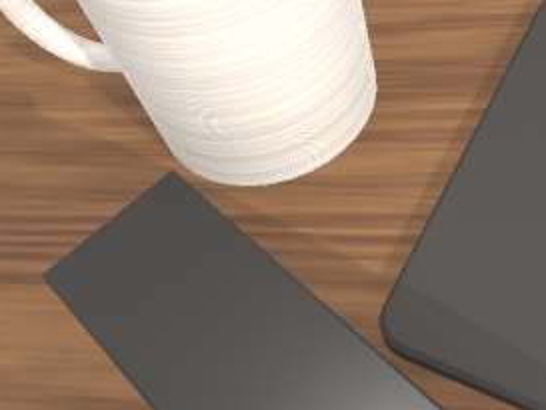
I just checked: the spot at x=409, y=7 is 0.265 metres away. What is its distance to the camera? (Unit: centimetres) 26.5 centimeters
